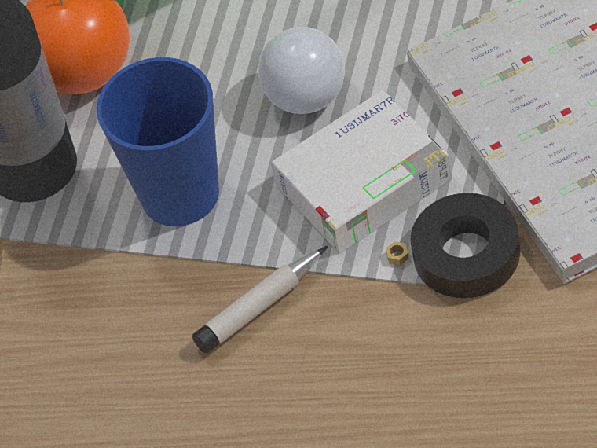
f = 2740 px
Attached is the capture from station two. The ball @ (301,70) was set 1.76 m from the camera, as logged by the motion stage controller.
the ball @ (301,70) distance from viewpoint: 1.76 m.
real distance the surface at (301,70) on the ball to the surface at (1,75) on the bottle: 0.2 m.
